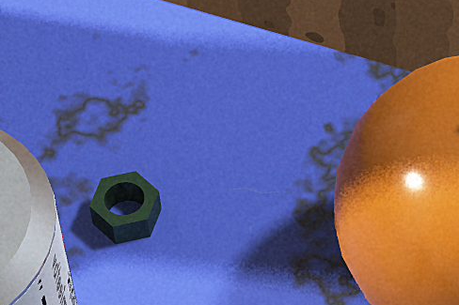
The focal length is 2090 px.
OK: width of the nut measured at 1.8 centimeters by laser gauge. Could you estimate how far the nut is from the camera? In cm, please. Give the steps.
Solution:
Actual span = 1.8 cm (as stated)
Edge pixels: (91, 214), (159, 200)
Span in the image = √((159 − 91)² + (214 − 200)²) = 69 px
Distance from the camera = focal length × actual span ÷ span in the image = 2090 × 1.8 ÷ 69 = 54.5 cm
